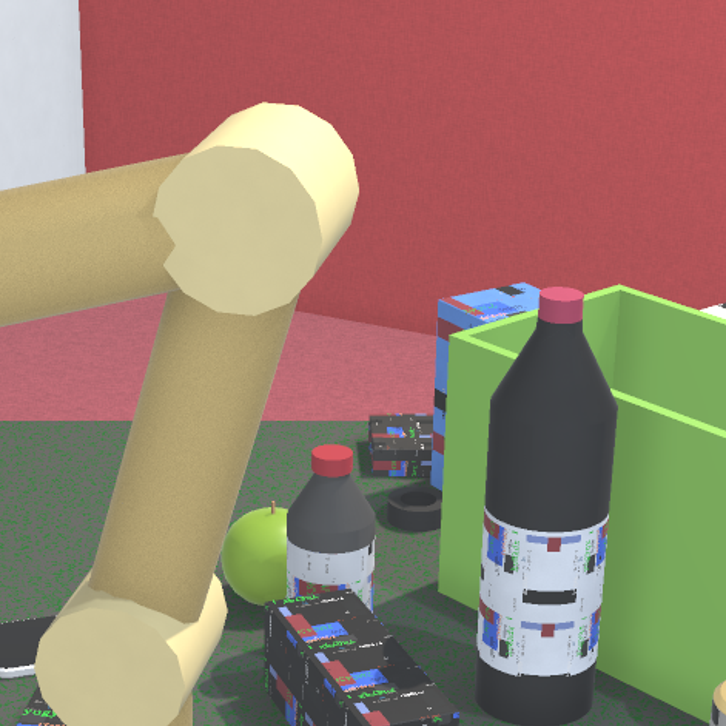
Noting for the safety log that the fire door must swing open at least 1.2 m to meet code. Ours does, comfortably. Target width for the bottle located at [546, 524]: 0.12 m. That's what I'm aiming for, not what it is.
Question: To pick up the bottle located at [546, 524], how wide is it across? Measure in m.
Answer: Approx. 0.09 m.

